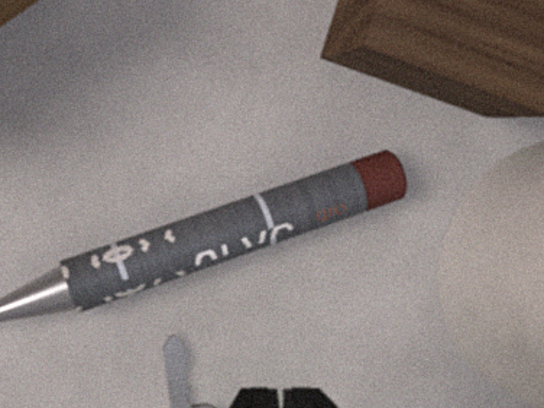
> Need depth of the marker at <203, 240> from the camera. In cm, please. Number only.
22.6
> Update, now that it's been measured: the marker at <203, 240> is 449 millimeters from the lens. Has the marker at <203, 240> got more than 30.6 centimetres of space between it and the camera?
Yes.
